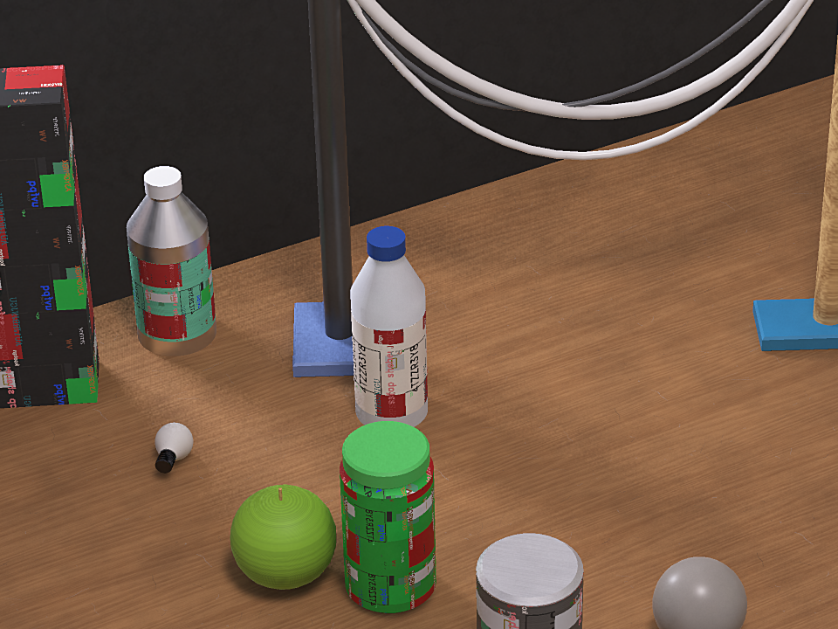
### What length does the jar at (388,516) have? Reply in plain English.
The span of the jar at (388,516) along its longest direction is 0.14 m.

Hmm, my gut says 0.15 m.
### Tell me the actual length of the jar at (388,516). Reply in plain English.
Along its longest axis, the jar at (388,516) measures 0.14 m.

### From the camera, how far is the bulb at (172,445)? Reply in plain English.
The z-distance from the camera to the bulb at (172,445) is 1.99 m.

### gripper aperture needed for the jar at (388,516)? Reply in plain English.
The jar at (388,516) measures 0.07 m across.

